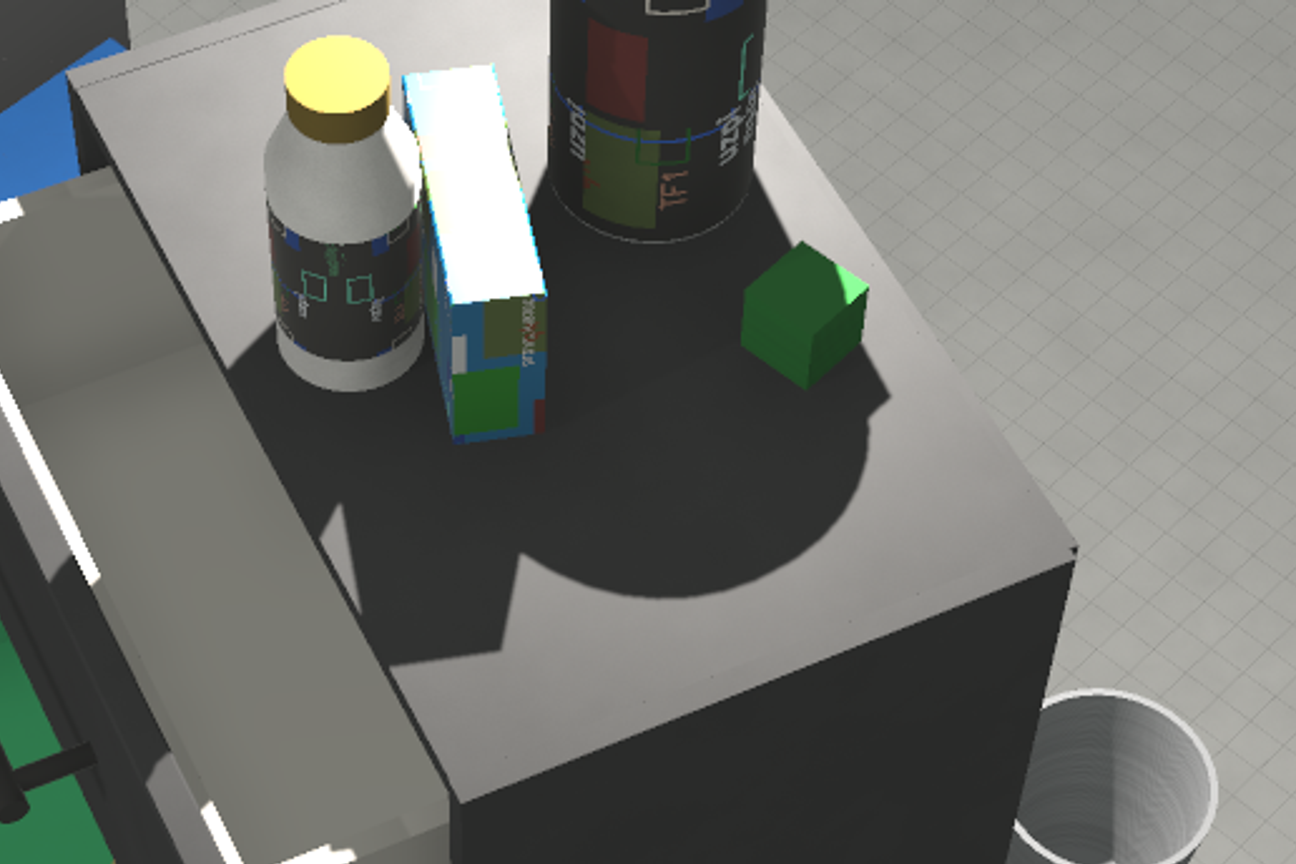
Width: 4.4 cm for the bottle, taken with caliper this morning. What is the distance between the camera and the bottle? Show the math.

Physical size = 4.4 cm (given)
Edge pixels: (270, 218), (420, 208)
Apparent size = sqrt((420 - 270)^2 + (218 - 208)^2) = 150 px
Focal length ≈ 3540 px
Depth = focal length * physical size / apparent size = 3540 * 4.4 / 150 = 103.8 cm
